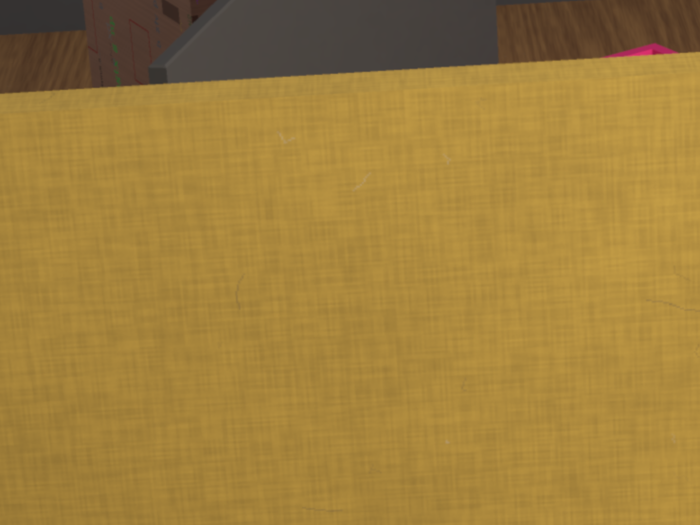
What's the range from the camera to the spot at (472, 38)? about 1590 mm
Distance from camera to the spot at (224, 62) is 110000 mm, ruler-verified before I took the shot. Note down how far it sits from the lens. It looks closer to 1166 mm, so I'd double-check that 110000 mm.
